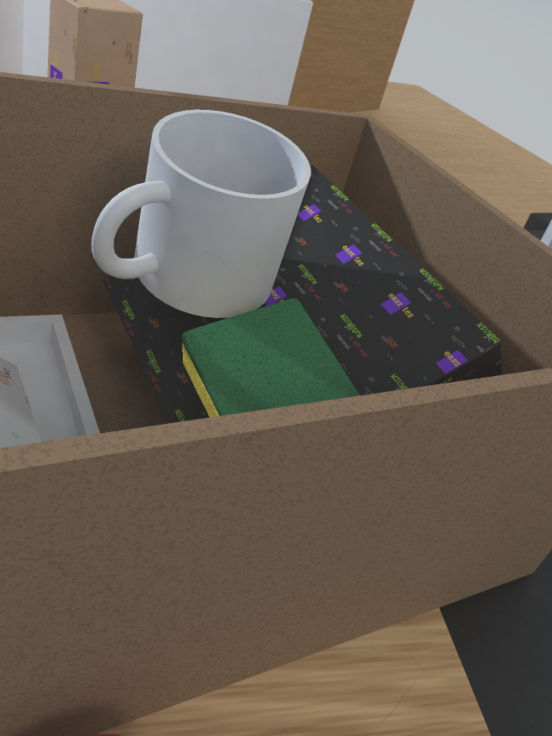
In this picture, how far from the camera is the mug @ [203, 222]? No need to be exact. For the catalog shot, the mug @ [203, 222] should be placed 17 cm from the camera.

31 cm

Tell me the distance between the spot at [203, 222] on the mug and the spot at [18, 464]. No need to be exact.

18 cm

